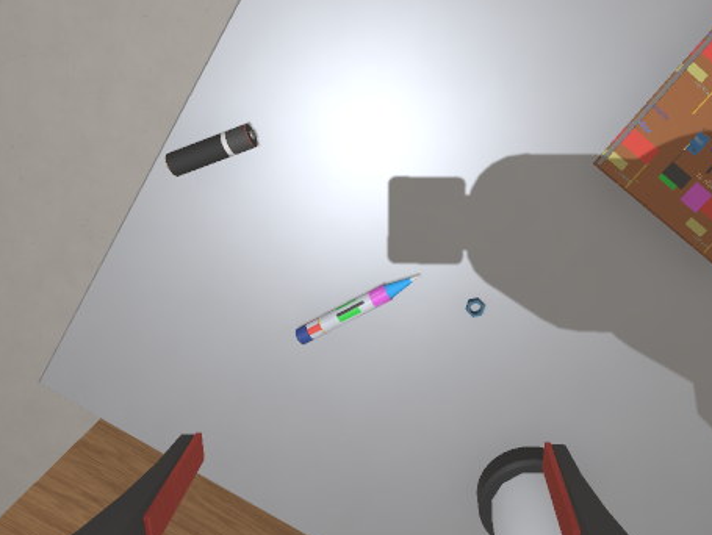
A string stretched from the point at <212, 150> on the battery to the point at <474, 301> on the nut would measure 0.225 m.
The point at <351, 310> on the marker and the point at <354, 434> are 0.117 m apart.
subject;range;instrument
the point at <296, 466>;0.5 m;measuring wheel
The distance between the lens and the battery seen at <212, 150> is 0.407 m.
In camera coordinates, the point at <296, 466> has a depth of 0.5 m.
